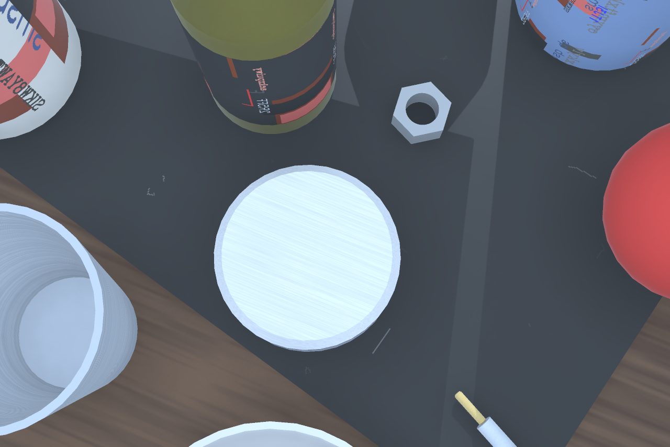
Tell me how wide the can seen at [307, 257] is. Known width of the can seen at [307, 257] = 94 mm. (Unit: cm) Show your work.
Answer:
Physical size ~ 9.4 cm, as given
So the width is 9.4 cm.
